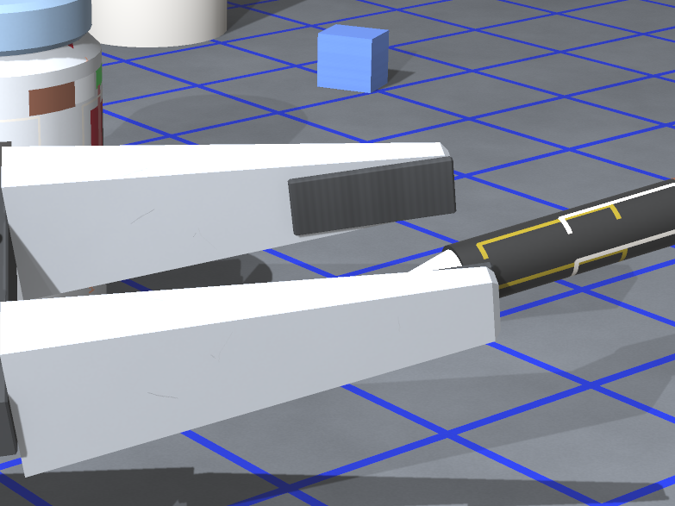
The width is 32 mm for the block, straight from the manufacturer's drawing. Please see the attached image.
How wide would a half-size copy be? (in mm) 16 mm
